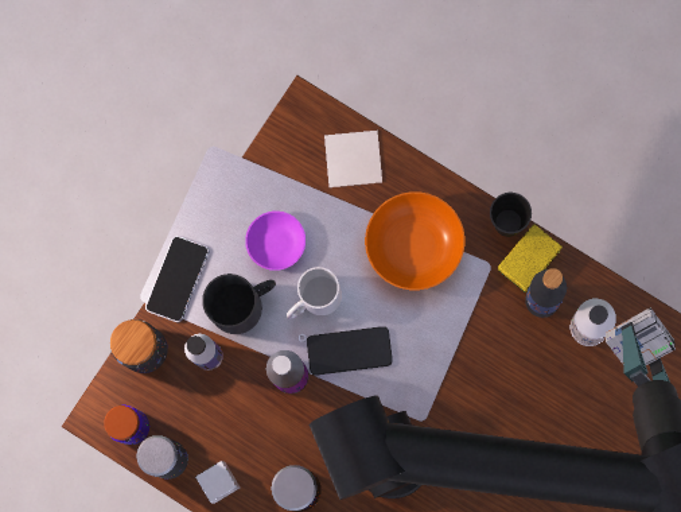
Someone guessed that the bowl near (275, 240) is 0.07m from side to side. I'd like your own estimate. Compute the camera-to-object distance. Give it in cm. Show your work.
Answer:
True size ≈ 10.2 cm
Edges: (254, 261), (296, 219)
Size in pixels = √((296 - 254)² + (261 - 219)²) = 59 px
Focal length ≈ 1540 px
Depth = focal length × true size / size in pixels = 1540 × 10.2 / 59 = 266.2 cm
